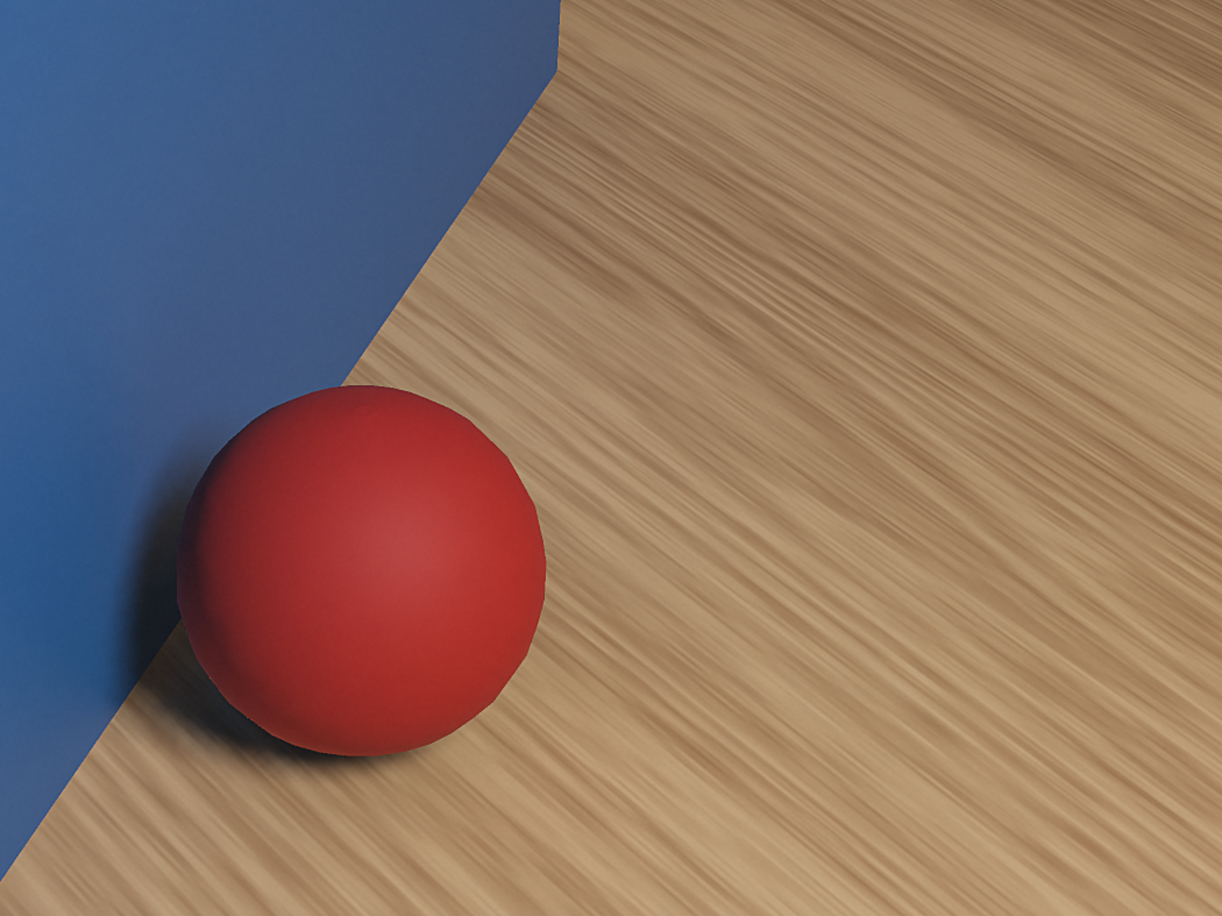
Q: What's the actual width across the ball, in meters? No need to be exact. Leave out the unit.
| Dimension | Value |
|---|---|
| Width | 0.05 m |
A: 0.05
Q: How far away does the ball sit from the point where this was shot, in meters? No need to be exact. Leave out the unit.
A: 0.47
